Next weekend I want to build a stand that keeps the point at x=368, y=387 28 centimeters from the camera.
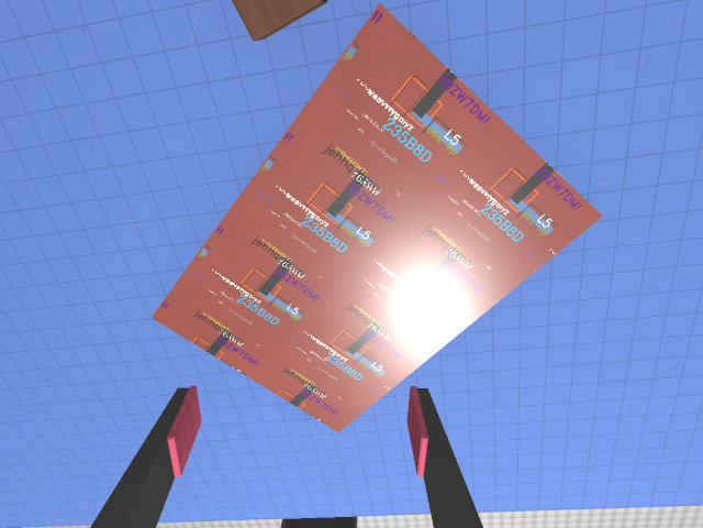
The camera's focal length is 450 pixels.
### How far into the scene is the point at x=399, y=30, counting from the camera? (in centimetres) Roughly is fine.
That's 20 centimeters.

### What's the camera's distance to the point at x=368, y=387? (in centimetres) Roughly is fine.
Approximately 30 centimeters.

